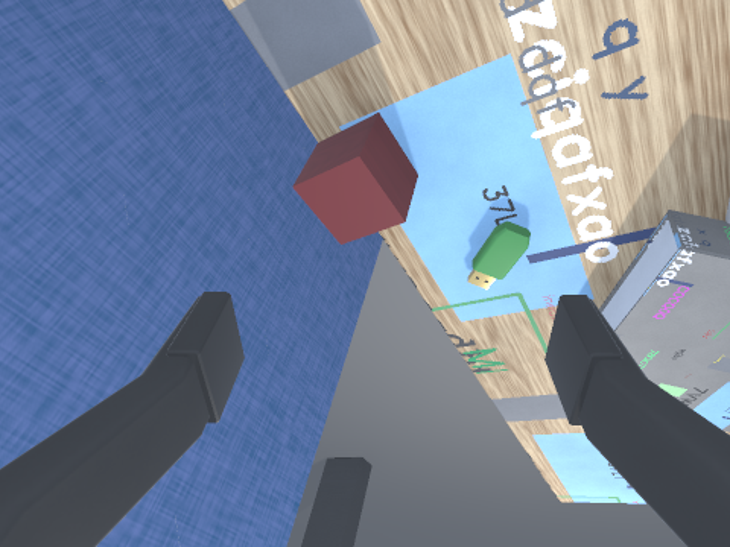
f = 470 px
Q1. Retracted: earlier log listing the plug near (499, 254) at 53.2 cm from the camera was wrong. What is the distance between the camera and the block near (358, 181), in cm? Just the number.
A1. 18.3

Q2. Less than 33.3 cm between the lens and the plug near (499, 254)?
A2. yes

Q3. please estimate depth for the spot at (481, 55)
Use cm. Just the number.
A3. 17

